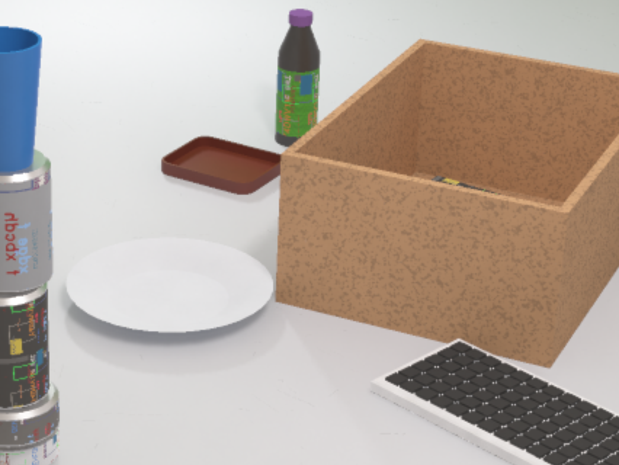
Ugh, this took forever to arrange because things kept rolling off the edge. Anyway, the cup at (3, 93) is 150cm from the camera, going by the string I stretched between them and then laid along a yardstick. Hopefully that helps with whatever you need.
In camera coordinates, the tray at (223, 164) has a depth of 231cm.
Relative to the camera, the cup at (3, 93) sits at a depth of 150cm.
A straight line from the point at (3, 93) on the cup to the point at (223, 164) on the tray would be 82cm long.
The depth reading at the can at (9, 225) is 155cm.
